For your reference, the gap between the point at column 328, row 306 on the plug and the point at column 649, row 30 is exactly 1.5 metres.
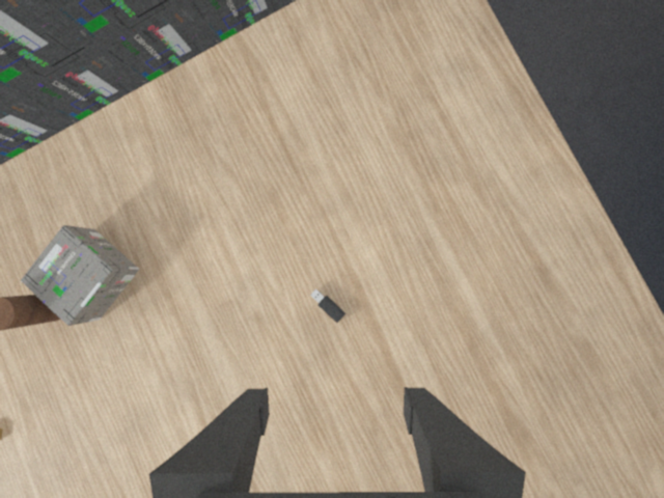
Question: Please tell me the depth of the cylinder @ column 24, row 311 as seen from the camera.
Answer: roughly 0.375 metres

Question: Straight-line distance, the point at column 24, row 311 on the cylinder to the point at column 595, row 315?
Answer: roughly 0.54 metres

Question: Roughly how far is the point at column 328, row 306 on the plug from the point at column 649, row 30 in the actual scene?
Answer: 1.5 metres

